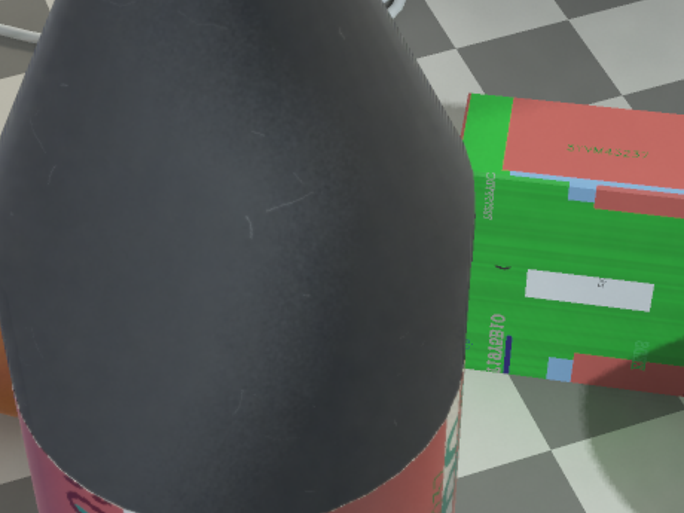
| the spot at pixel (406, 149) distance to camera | 26.4 centimetres |
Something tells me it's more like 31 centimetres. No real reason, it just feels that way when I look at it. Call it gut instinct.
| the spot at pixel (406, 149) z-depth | 26.4 centimetres |
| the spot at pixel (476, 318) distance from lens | 48.7 centimetres |
